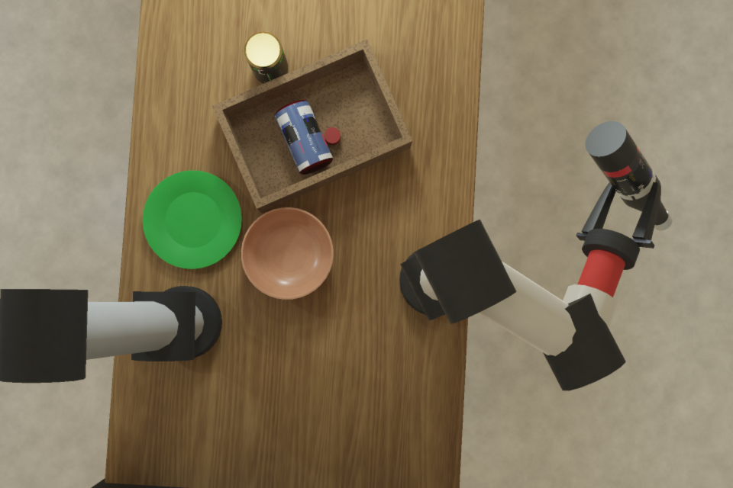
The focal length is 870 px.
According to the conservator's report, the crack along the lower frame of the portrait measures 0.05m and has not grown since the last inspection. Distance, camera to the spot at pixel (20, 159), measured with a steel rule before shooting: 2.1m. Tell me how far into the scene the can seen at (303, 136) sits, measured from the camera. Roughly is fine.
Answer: 1.3m
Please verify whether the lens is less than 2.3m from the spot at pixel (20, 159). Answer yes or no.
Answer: yes
